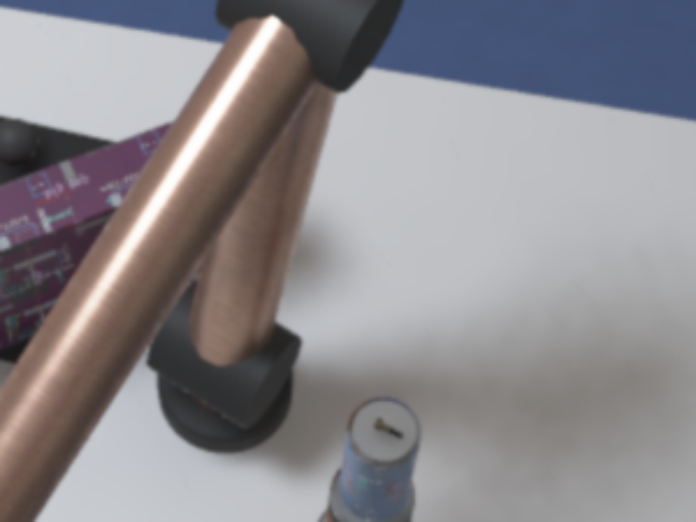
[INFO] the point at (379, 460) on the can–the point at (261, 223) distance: 21 cm
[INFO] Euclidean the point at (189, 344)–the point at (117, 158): 16 cm
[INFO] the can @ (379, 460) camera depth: 156 cm
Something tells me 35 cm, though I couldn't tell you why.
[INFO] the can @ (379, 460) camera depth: 156 cm
